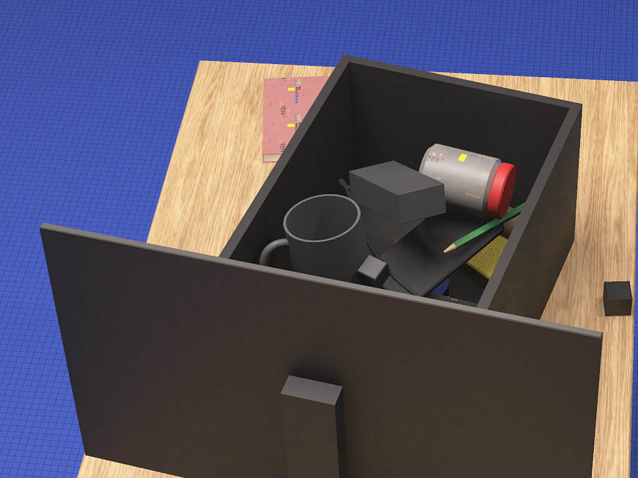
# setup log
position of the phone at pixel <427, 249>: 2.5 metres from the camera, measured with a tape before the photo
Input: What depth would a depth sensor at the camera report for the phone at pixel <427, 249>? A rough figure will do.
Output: 2.5 metres
